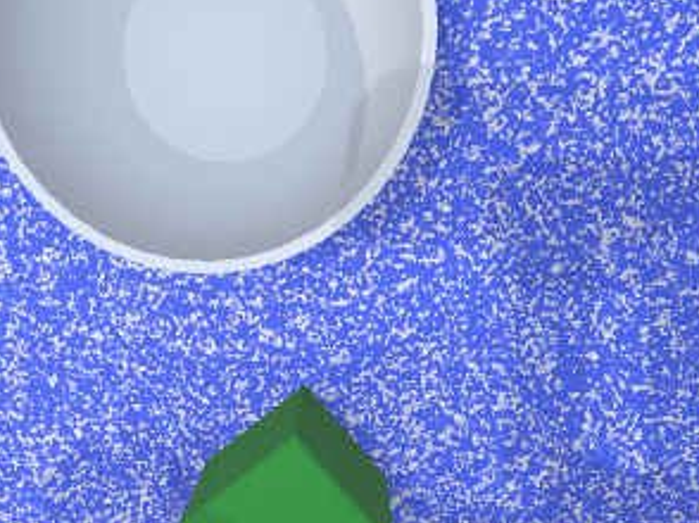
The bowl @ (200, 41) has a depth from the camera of 18.9 cm.
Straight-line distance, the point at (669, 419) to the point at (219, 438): 13.3 cm.
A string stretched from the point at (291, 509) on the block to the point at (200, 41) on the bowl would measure 12.4 cm.
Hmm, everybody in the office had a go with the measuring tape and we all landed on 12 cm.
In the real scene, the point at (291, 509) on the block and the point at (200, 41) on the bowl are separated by 12 cm, point to point.
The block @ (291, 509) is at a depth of 16.8 cm.
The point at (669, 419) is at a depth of 20.4 cm.
